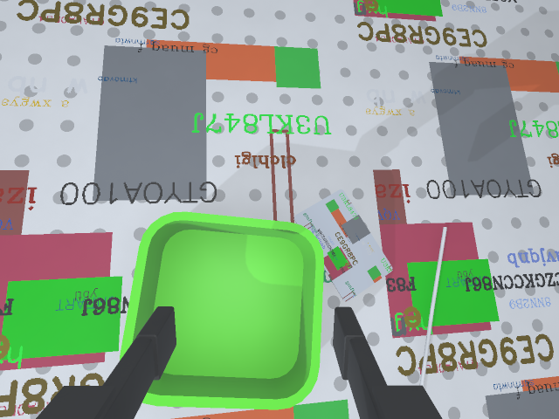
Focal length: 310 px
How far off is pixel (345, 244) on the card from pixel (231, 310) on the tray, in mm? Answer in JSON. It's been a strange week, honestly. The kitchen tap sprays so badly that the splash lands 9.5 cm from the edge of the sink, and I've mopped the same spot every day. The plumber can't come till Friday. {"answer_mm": 111}
